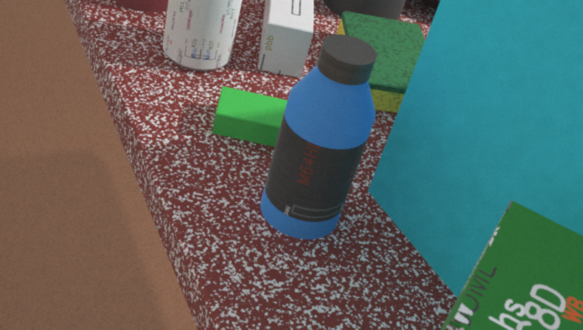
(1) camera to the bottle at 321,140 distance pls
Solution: roughly 16.3 in
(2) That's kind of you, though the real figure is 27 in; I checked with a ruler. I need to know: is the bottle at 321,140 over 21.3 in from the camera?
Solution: yep
